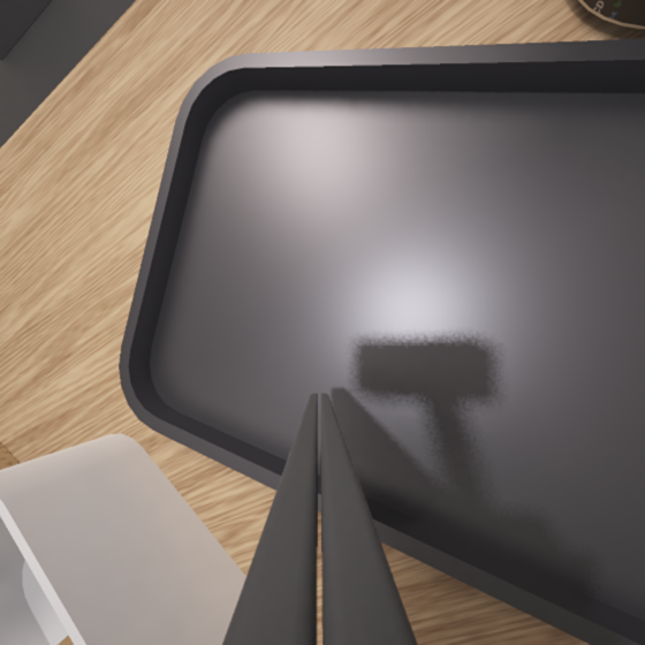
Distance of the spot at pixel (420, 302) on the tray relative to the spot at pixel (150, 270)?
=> As the crow flies, the spot at pixel (420, 302) on the tray to the spot at pixel (150, 270) is 13.7 centimeters.
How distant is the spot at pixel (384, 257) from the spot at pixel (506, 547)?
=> The direct distance between the spot at pixel (506, 547) and the spot at pixel (384, 257) works out to 12.3 centimeters.
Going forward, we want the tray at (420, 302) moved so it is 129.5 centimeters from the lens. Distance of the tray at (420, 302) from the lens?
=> The distance from the camera to the tray at (420, 302) is 12.1 centimeters.
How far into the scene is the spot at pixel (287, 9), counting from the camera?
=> The camera is separated from the spot at pixel (287, 9) by 15 centimeters.
